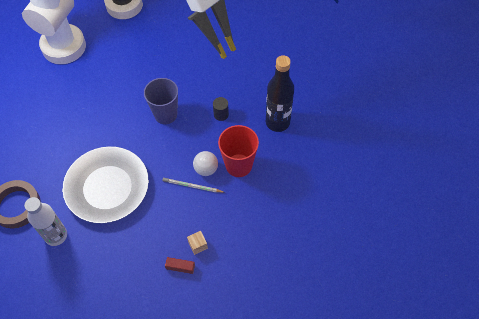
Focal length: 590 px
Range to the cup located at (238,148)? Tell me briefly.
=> Approximately 1.35 m.
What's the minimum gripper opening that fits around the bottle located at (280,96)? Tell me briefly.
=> Close to 0.06 m.
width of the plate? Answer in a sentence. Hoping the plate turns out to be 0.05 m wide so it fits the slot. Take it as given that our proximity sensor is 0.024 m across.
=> It's about 0.19 m across.
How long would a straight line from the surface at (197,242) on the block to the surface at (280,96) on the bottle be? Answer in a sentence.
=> That's roughly 0.36 m.
